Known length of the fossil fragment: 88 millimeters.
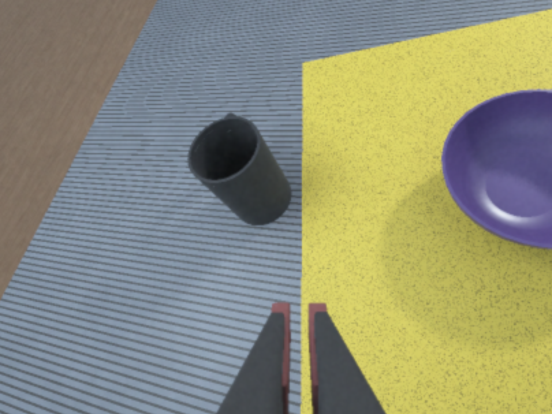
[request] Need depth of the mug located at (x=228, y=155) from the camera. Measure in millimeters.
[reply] 389
